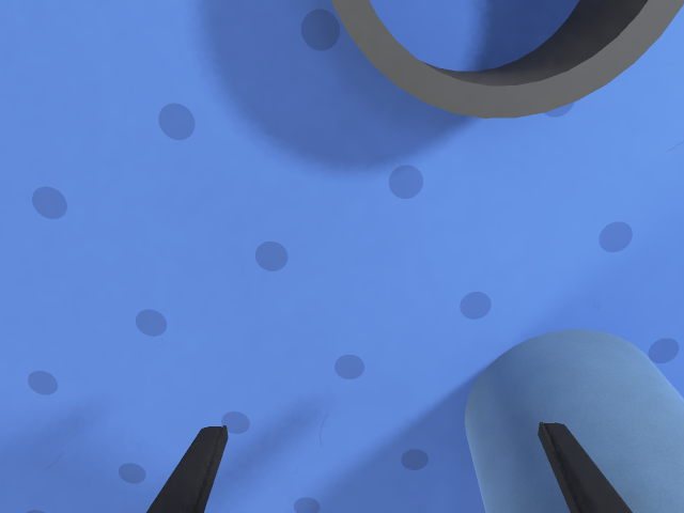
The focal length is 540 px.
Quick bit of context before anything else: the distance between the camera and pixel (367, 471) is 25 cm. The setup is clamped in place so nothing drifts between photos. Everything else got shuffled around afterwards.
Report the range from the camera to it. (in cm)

25 cm

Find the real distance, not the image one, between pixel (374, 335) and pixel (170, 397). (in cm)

9.4 cm

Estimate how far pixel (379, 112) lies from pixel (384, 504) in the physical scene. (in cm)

18.5 cm

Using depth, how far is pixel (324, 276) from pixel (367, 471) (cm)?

10.2 cm

